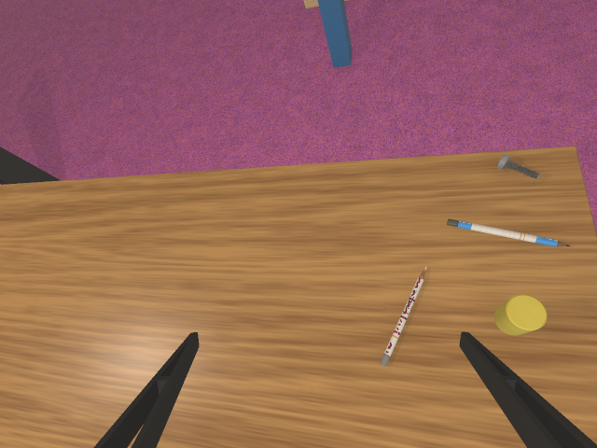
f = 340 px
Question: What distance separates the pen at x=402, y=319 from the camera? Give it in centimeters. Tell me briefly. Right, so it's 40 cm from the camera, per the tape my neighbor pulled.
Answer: 40 cm.

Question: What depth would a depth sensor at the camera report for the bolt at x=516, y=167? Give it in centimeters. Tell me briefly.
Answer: 42.6 cm from the camera.

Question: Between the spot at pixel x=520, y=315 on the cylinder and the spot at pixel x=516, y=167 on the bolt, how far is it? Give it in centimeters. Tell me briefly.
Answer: 19.4 cm

